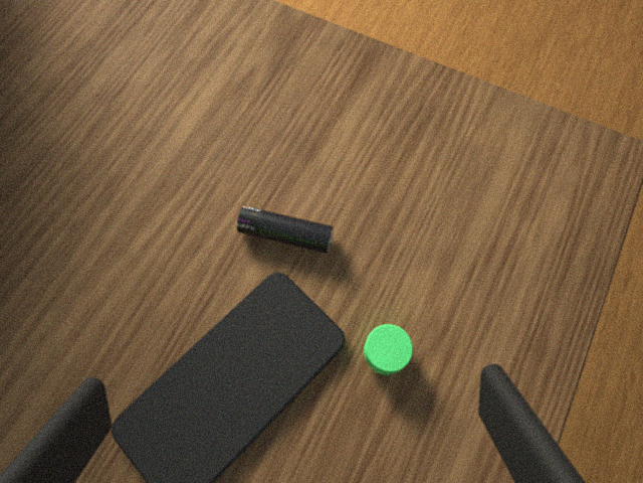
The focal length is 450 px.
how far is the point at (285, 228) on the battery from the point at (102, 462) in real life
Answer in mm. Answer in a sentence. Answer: It comes to 196 mm.
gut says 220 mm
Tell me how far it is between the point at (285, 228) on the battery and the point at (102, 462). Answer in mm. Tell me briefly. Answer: Straight line: 196 mm.
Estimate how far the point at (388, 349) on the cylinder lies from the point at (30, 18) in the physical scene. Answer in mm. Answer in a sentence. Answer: They're about 458 mm apart.
